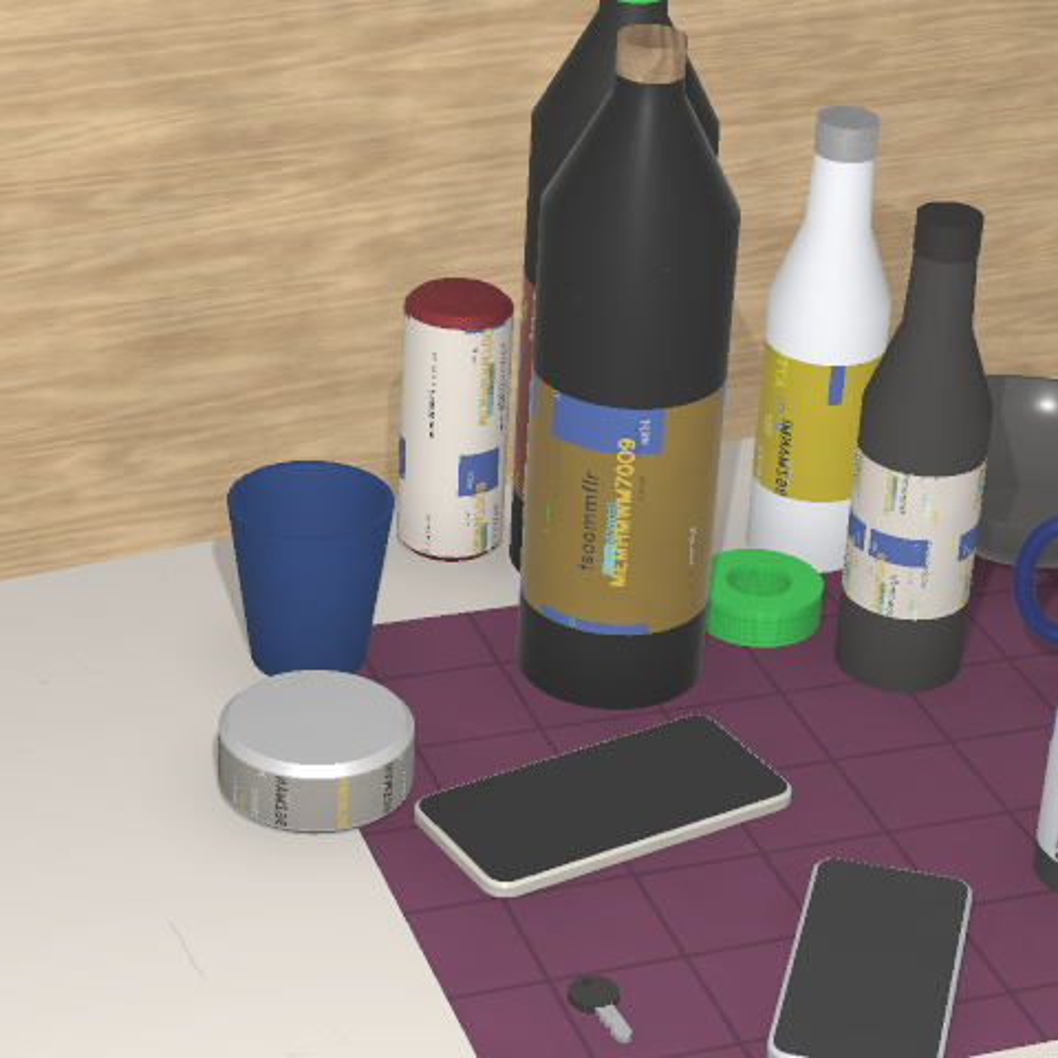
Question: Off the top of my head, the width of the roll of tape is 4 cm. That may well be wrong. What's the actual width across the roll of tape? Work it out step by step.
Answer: Distance from the camera ≈ 152.7 cm
Endpoints: (708, 593), (820, 603)
Size in the image = √((820 − 708)² + (603 − 593)²) = 112 px
Focal length ≈ 3180 px
Physical size = distance from the camera × size in the image ÷ focal length = 152.7 × 112 ÷ 3180 = 5.4 cm
